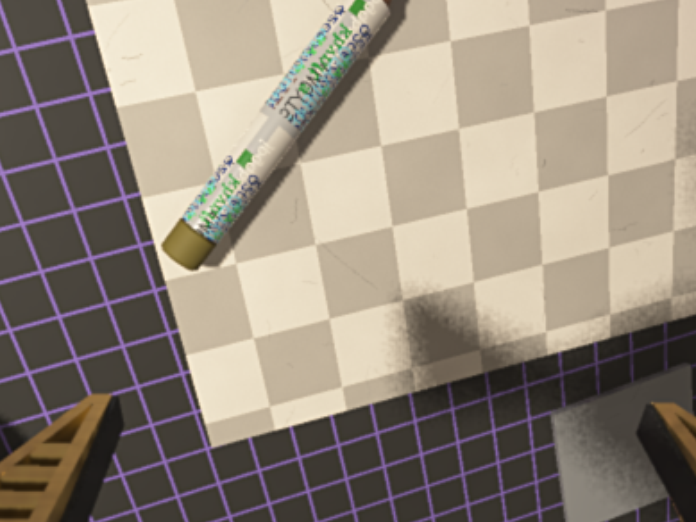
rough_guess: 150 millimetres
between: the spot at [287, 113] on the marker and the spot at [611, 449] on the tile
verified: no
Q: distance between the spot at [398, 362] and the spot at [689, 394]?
141 millimetres
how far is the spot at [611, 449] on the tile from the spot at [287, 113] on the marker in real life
209 millimetres
